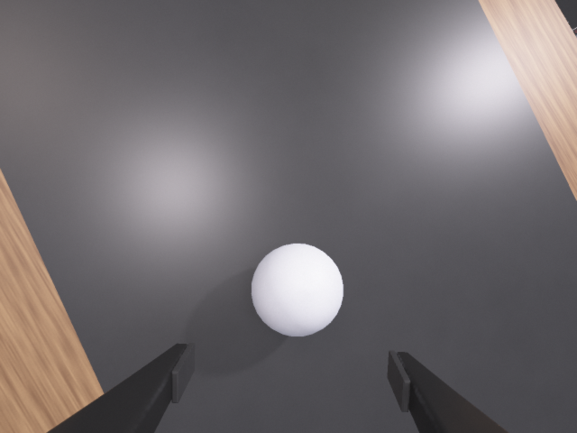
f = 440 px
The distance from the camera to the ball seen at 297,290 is 7.9 inches.
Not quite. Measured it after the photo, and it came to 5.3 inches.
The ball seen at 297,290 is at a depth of 5.3 inches.
